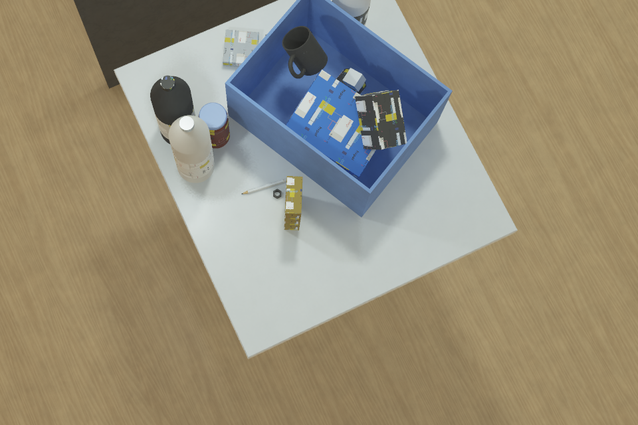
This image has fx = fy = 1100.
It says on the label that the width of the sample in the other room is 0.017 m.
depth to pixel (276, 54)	2.6 m
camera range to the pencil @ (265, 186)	2.6 m
